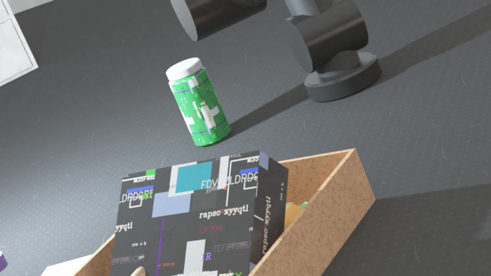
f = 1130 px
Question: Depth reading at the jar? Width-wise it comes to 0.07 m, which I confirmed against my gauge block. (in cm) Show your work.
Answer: Actual size ≈ 7.0 cm (your figure)
Endpoints: (180, 110), (216, 94)
Apparent size = sqrt((216 - 180)^2 + (110 - 94)^2) = 39 px
Distance from the camera = focal length * actual size / apparent size = 1130 * 7.0 / 39 = 202.8 cm
